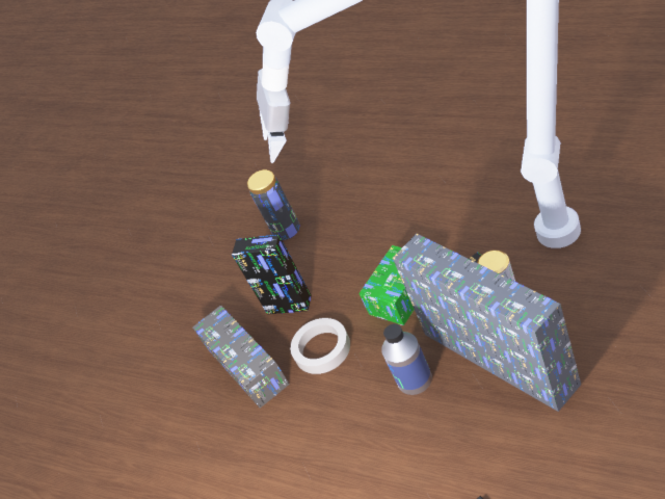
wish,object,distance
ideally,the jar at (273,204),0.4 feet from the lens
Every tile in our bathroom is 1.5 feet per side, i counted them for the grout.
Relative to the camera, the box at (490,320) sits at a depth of 4.8 feet.
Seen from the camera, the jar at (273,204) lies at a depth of 6.3 feet.
